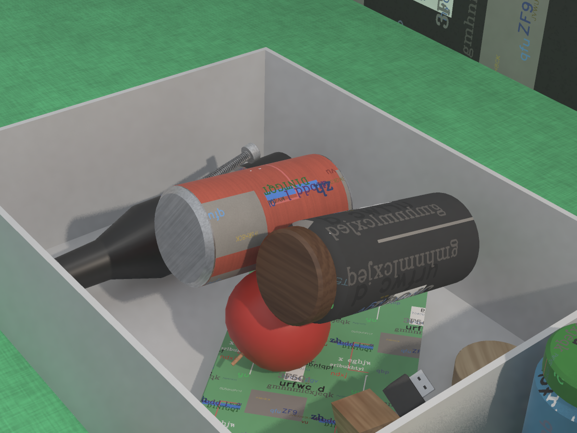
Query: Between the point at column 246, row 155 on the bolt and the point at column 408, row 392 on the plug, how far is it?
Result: roughly 11.1 in
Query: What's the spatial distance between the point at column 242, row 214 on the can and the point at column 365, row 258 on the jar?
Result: roughly 3.3 in
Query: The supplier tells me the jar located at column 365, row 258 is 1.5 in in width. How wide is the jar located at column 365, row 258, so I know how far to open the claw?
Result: 1.5 in
